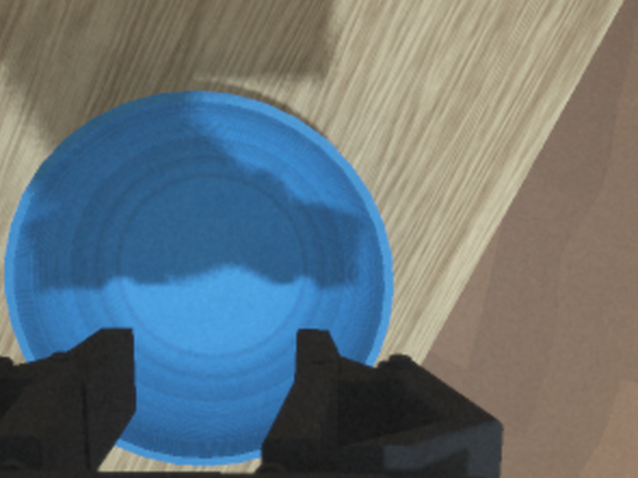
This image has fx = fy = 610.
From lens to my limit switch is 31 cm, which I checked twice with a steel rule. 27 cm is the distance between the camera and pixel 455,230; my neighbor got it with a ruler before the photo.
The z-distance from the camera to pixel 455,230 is 27 cm.
